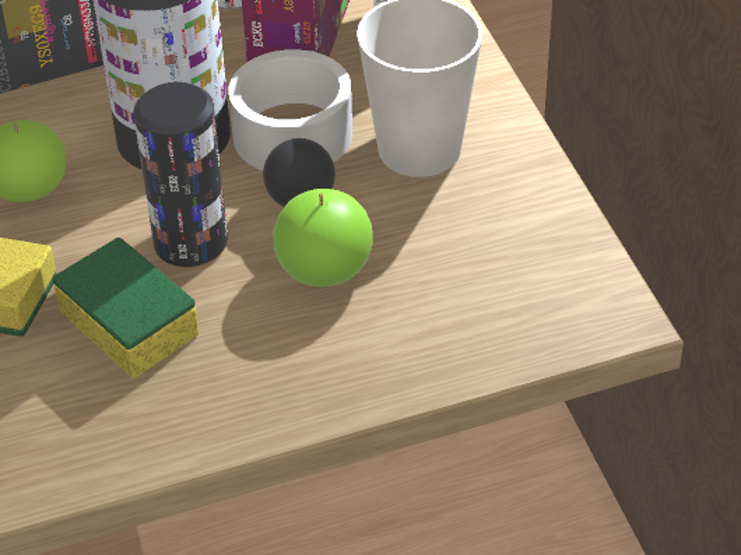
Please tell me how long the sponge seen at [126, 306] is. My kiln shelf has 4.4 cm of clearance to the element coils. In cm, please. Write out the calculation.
Distance from the camera ~ 105.0 cm
Edge pixels: (78, 261), (175, 350)
Apparent span = sqrt((175 - 78)**2 + (350 - 261)**2) = 132 px
Focal length ~ 1560 px
Actual span = distance from the camera * apparent span / focal length = 105.0 * 132 / 1560 = 8.9 cm
